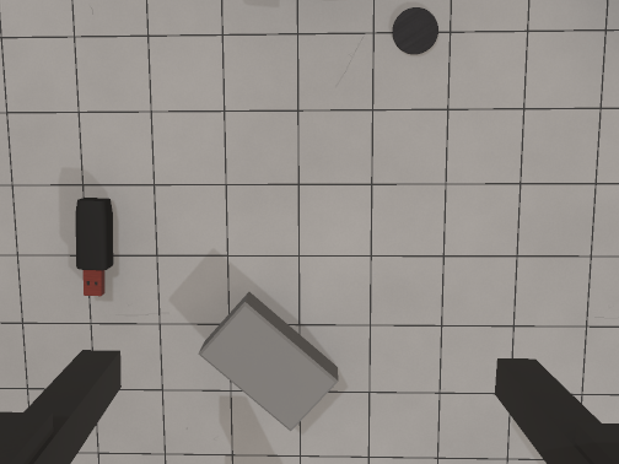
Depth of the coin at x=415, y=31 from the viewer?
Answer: Its depth is about 246mm.
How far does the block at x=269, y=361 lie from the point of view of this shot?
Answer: That's 256mm.
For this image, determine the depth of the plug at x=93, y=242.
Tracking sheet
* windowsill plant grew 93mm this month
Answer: Close to 254mm.
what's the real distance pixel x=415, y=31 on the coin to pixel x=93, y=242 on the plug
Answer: Estimated: 162mm.
